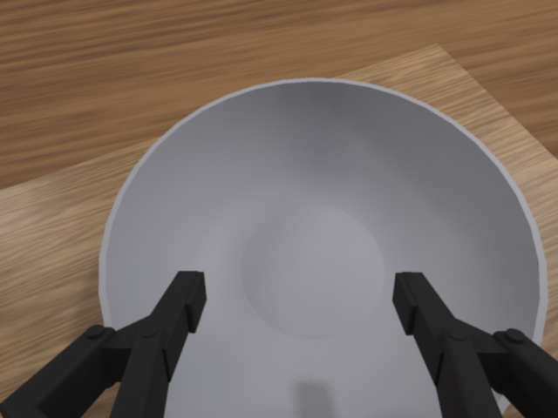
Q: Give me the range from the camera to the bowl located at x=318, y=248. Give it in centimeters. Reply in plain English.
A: Around 22cm.
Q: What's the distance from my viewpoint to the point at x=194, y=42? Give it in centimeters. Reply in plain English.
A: It's roughly 33cm from the lens.
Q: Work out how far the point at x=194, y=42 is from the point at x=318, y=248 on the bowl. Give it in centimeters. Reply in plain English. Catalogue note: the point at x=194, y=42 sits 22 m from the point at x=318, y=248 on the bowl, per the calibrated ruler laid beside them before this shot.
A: Roughly 22cm. The 22 m figure must have the wrong number or unit.
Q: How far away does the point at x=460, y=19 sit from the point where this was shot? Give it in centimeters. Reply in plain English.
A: 33cm.
